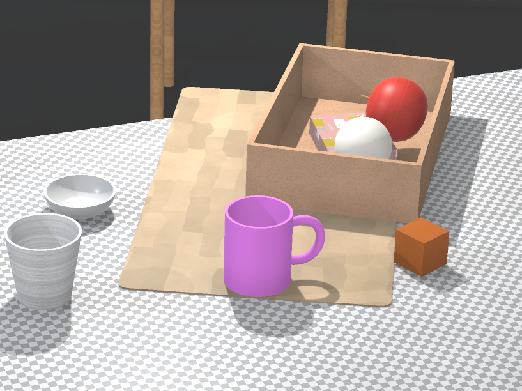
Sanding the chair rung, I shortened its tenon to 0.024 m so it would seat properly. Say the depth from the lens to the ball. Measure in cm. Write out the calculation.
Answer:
Physical size ≈ 6.3 cm
Edge pixels: (337, 133), (391, 139)
Size in the image = √((391 - 337)² + (139 - 133)²) = 54 px
Focal length ≈ 1840 px
Distance = focal length · physical size / size in the image = 1840 · 6.3 / 54 = 214.7 cm
